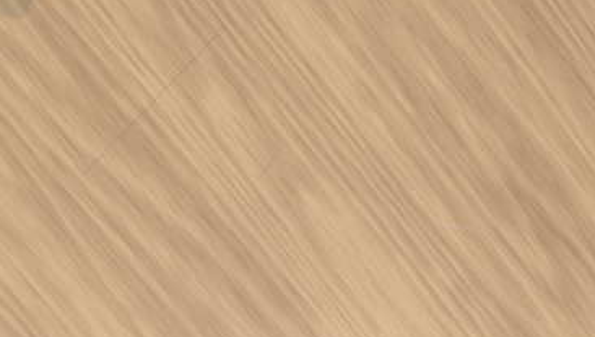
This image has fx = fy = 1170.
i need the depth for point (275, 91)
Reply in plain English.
The distance between the lens and point (275, 91) is 243 mm.
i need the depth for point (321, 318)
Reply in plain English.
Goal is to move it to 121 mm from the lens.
The range from the camera to point (321, 318) is 253 mm.
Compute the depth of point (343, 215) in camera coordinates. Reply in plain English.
Point (343, 215) sits 249 mm from the camera.
